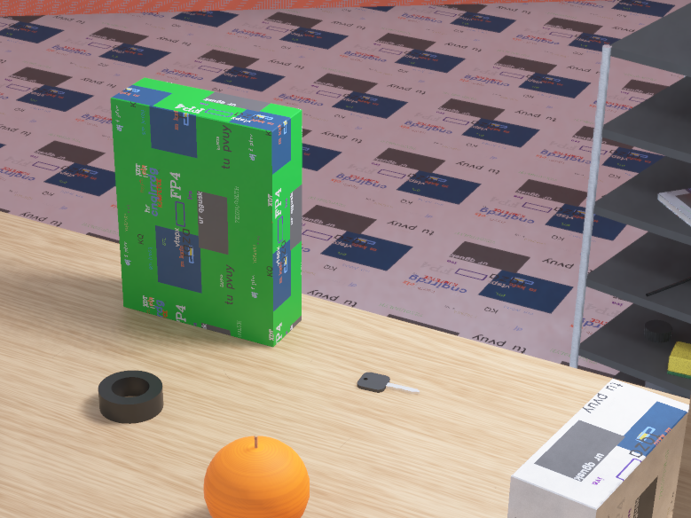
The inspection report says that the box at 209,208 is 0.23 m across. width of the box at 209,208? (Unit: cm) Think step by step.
Real span: about 23.0 cm (given)
Answer: 23.0 cm
